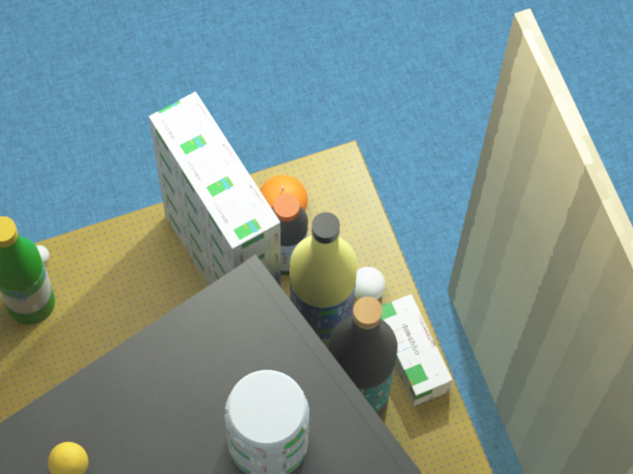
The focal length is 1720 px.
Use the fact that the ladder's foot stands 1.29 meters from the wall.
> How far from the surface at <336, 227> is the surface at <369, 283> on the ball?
approx 0.27 meters
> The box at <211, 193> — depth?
1.86 meters or so.
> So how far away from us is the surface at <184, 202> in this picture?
Approximately 1.97 meters.
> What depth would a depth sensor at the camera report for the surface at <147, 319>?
Its depth is about 2.1 meters.
